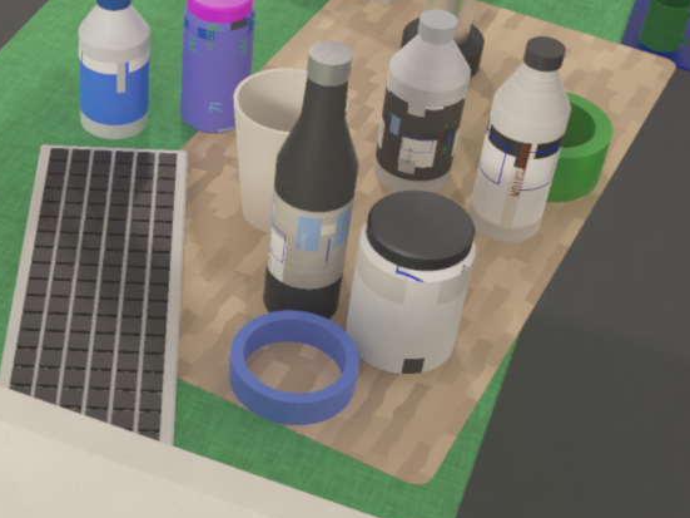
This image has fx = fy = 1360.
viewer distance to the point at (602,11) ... 146 centimetres
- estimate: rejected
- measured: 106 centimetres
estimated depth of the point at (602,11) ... 106 centimetres
